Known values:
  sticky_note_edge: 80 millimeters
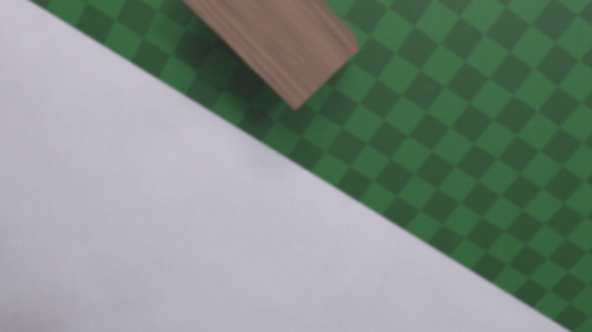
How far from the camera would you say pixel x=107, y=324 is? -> ~472 millimeters
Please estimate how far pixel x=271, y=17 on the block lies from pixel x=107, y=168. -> ~178 millimeters
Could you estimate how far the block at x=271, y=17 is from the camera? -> ~320 millimeters
